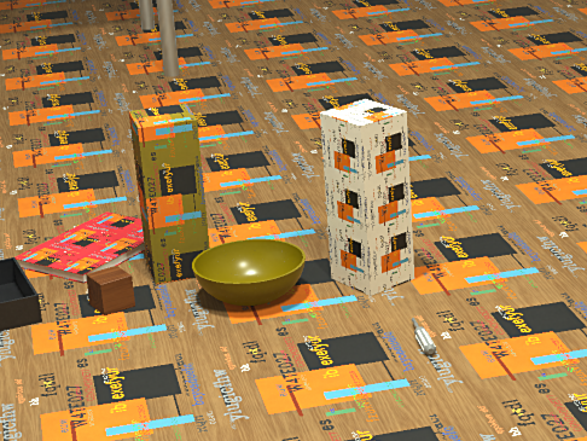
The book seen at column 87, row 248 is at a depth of 6ft.
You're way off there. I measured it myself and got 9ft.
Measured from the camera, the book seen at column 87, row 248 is 9ft away.
